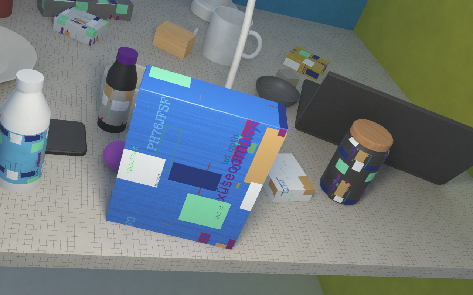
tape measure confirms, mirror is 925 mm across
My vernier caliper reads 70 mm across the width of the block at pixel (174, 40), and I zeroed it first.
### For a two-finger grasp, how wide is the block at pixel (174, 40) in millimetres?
70

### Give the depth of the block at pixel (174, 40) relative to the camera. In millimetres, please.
935

